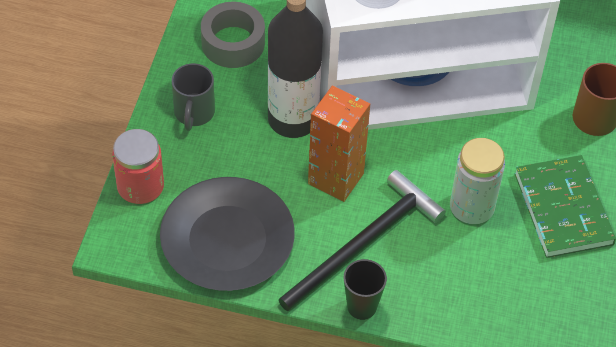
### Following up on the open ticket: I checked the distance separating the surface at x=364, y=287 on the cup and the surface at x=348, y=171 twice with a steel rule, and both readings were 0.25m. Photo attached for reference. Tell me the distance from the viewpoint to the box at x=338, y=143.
~3.08m

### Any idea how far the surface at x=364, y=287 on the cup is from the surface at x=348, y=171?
0.25m

